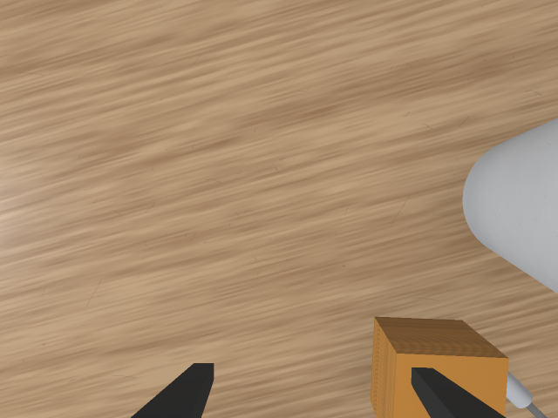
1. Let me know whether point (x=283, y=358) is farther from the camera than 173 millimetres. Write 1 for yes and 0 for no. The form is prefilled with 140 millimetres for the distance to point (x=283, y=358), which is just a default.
1
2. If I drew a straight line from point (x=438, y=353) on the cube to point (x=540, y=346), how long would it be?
83 millimetres
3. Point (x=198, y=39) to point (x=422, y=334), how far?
182 millimetres
